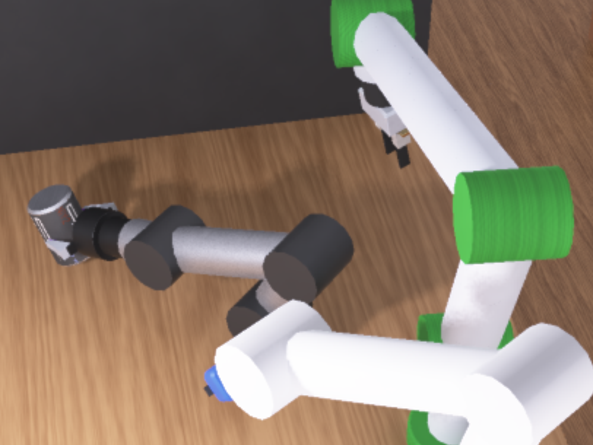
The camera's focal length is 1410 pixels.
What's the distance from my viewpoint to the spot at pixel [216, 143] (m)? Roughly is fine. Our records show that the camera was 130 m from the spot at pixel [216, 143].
I think there's been a mix-up: it looks like 2.5 m, not 130 m.
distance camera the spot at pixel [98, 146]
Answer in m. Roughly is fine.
Roughly 2.5 m.
